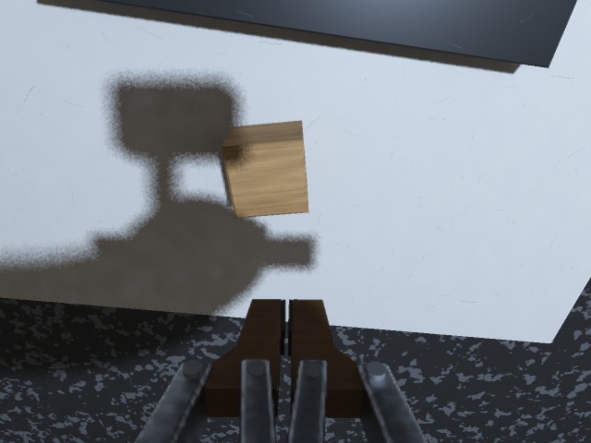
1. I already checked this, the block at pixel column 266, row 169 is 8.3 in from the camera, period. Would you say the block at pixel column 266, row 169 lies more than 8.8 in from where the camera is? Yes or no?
No
